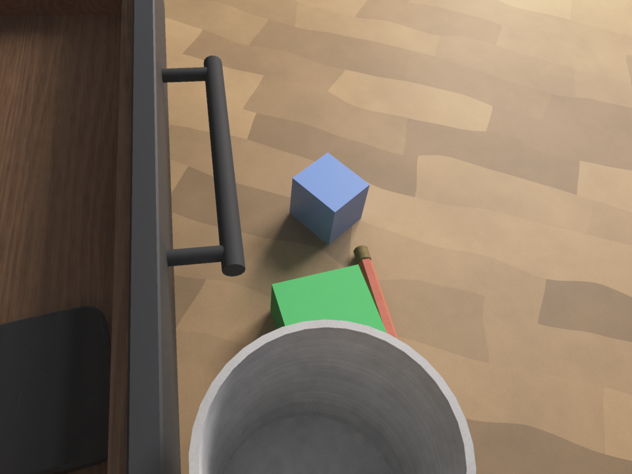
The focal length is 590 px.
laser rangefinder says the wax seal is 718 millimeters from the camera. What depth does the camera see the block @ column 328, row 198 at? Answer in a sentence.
The distance from the camera to the block @ column 328, row 198 is 328 millimeters.
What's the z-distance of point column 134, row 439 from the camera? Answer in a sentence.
The camera sees point column 134, row 439 at a depth of 196 millimeters.
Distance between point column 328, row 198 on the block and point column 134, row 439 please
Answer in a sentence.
The direct distance between point column 328, row 198 on the block and point column 134, row 439 works out to 173 millimeters.
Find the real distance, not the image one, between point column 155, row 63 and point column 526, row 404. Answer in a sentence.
Measured in 3D, the distance from point column 155, row 63 to point column 526, row 404 is 261 millimeters.
